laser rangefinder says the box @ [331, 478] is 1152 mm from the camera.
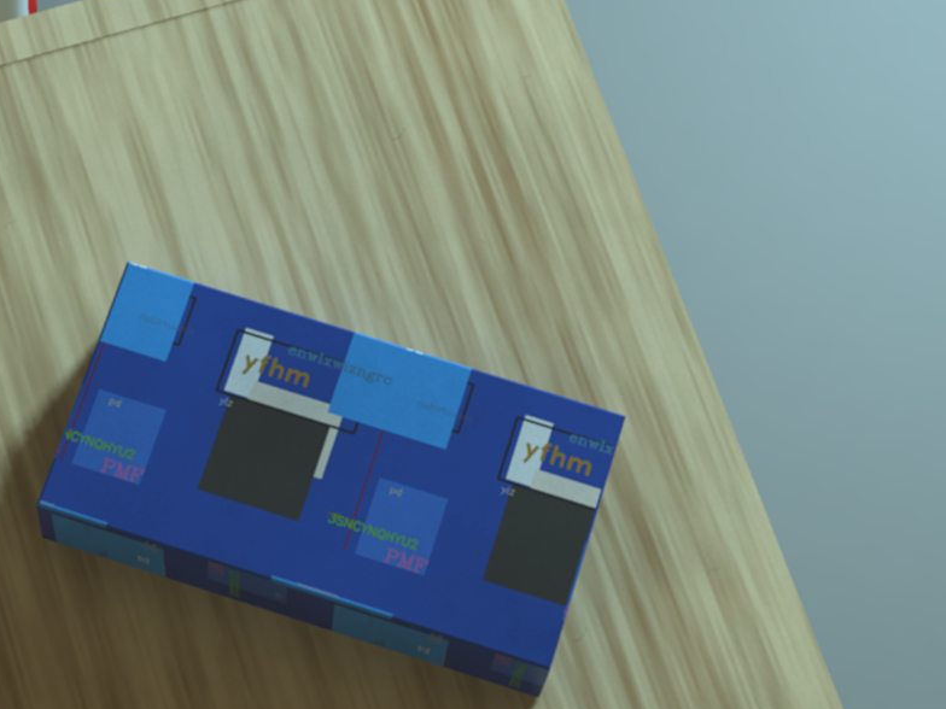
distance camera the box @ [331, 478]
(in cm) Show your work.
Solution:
Depth: about 115.2 cm, as given
No estimate is needed, so the answer is 115.2 cm.
